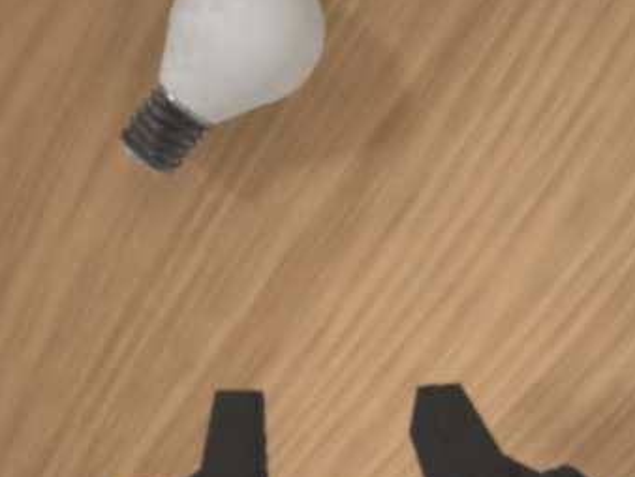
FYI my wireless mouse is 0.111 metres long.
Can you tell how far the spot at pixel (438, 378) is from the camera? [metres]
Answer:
0.302 metres from the camera.
